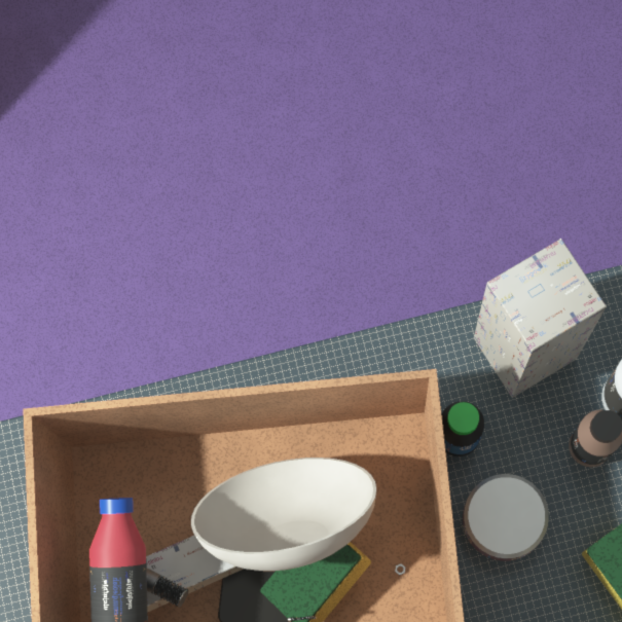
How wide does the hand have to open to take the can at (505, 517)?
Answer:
I'd say 0.3 feet.
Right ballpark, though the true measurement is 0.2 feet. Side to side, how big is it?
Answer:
0.2 feet wide.
